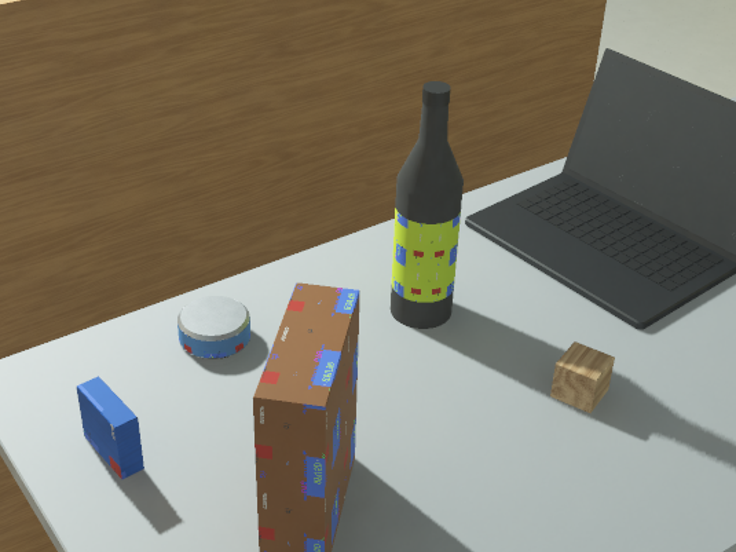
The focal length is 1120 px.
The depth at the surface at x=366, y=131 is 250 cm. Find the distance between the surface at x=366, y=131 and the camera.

The depth is 250 cm.

